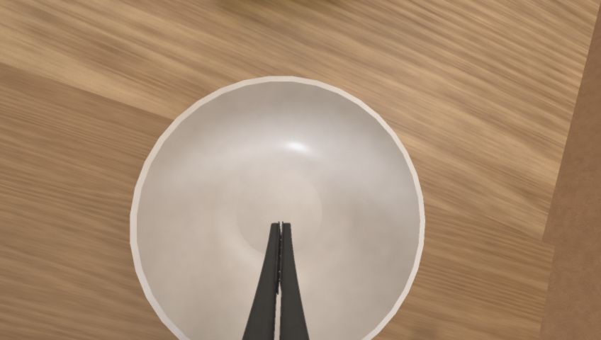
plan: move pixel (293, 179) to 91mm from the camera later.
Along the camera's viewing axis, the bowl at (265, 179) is 203mm out.
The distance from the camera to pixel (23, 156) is 185mm.
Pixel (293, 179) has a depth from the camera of 206mm.
